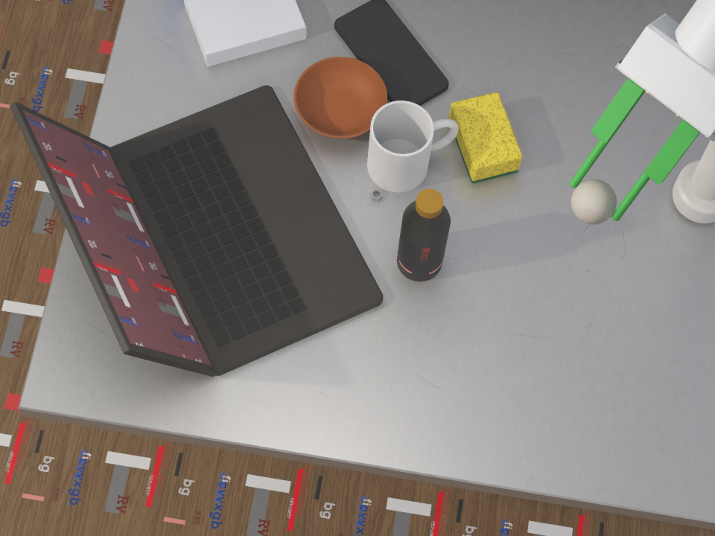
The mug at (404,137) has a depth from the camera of 193 cm.
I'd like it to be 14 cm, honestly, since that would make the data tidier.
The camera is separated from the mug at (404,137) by 193 cm.
